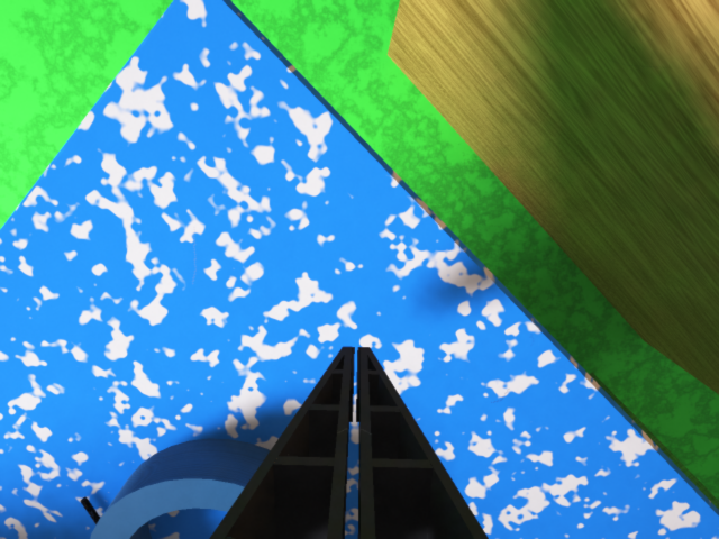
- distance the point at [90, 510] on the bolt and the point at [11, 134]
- Taking depth into account, the point at [90, 510] on the bolt and the point at [11, 134] are 100.7 cm apart.
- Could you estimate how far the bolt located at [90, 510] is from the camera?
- The camera sees the bolt located at [90, 510] at a depth of 20.1 cm.
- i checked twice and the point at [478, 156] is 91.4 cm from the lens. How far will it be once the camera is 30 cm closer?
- That comes to 61.4 cm.
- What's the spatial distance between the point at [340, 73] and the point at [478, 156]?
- Between the point at [340, 73] and the point at [478, 156], the distance is 33.6 cm.
